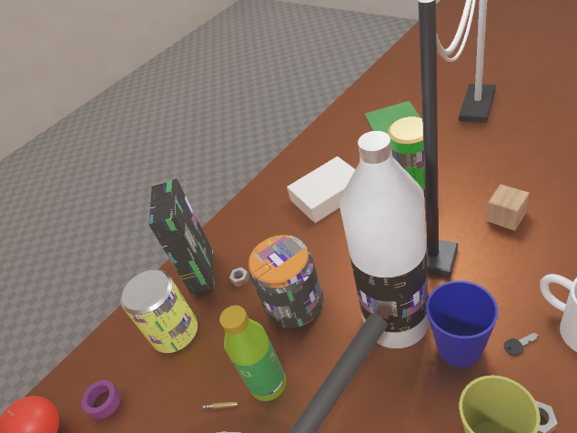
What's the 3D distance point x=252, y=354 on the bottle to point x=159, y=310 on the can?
Around 162 millimetres.
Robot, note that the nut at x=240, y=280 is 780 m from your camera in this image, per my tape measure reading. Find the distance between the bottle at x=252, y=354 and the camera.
Around 574 millimetres.
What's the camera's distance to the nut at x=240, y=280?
780 m can't be right. It looks like about 784 millimetres.
